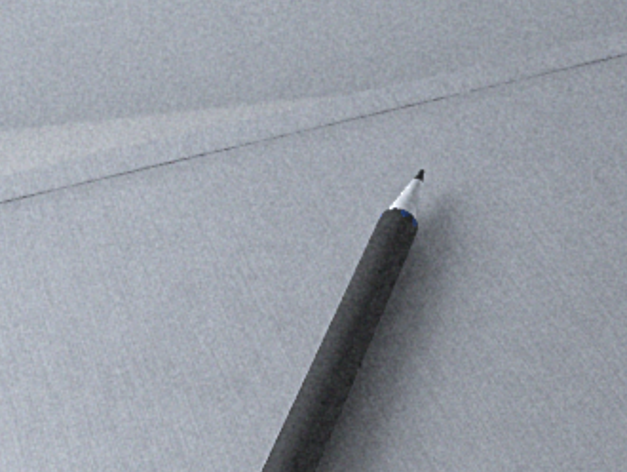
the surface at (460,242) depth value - 31.3 cm.
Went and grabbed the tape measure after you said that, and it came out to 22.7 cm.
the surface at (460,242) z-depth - 22.7 cm.
